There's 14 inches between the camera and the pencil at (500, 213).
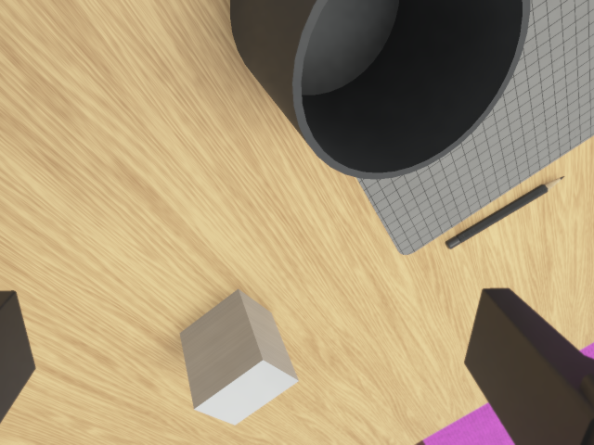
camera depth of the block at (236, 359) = 11 inches
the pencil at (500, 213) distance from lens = 14 inches
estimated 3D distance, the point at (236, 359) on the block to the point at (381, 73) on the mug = 7 inches
